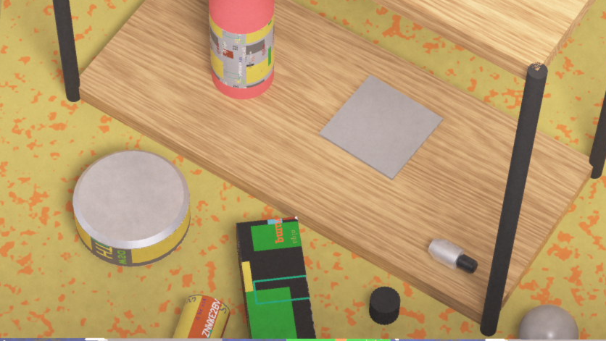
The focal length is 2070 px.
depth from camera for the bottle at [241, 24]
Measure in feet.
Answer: 4.9 ft.
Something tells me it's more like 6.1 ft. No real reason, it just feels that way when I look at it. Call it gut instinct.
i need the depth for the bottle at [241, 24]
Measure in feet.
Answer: 4.9 ft.
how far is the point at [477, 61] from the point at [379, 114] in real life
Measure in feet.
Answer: 0.3 ft.
